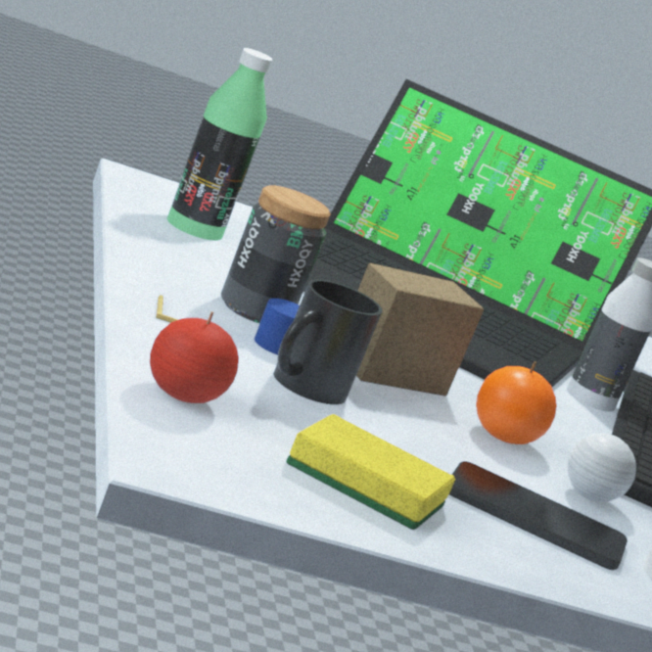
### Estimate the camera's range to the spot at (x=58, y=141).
That's 4.58 m.

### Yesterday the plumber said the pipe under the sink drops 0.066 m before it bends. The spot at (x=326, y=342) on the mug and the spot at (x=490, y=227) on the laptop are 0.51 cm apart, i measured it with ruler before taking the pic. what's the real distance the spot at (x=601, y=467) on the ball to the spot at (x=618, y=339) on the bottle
0.28 m

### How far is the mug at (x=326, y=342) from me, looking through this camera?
Approximately 1.37 m.

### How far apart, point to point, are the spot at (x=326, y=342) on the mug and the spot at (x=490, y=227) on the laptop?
It looks closer to 0.51 m, so I'd double-check that 0.51 cm.

